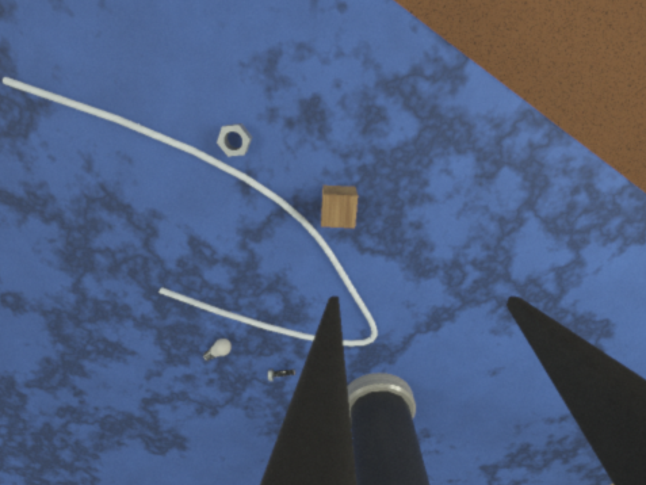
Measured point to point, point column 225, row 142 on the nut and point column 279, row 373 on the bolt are 27.4 cm apart.
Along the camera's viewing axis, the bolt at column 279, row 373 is 43.3 cm out.
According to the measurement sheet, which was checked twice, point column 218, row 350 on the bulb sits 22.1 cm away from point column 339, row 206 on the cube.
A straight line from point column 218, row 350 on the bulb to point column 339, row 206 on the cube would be 22.1 cm long.
